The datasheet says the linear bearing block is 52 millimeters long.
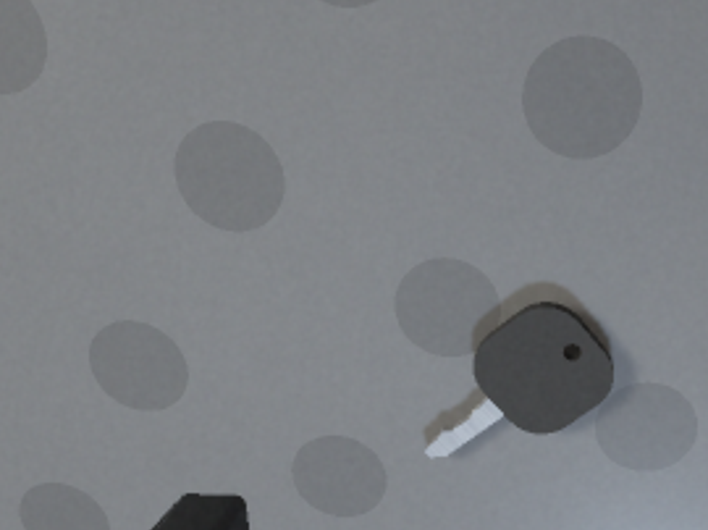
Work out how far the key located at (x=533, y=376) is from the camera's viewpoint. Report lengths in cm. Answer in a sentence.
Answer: Its depth is about 18.2 centimetres.
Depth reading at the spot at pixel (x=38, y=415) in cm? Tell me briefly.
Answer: Somewhere near 22.2 centimetres.
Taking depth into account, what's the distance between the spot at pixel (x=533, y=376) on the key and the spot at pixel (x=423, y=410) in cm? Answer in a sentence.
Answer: It comes to 2.8 centimetres.
